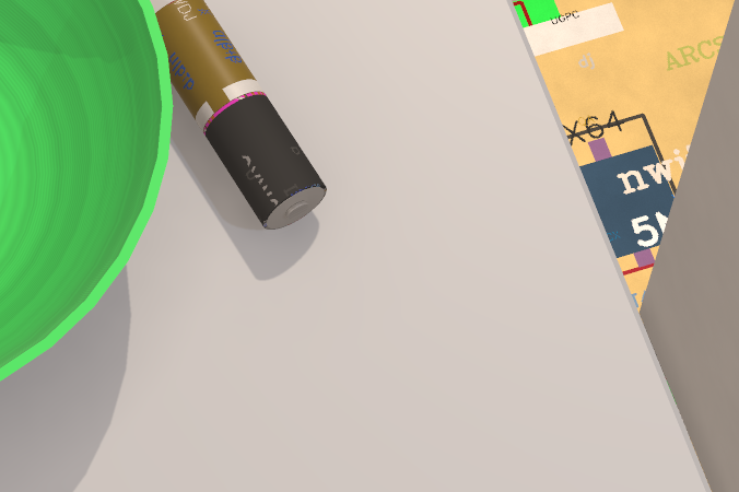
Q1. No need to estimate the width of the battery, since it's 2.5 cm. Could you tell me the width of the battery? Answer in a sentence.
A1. Edge to edge, the battery spans 2.5 cm.

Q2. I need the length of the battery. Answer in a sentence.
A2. The span of the battery along its longest direction is 8.9 cm.

